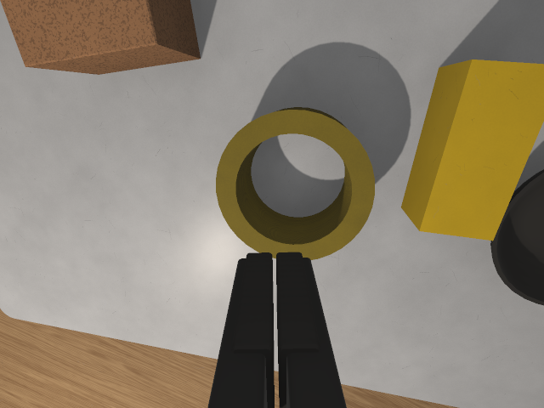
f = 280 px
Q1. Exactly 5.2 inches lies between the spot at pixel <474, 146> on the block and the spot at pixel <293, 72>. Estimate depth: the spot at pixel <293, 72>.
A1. 8.3 inches

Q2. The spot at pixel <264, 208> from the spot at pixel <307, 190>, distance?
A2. 1.6 inches

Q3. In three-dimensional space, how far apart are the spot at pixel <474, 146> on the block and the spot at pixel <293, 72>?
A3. 5.2 inches

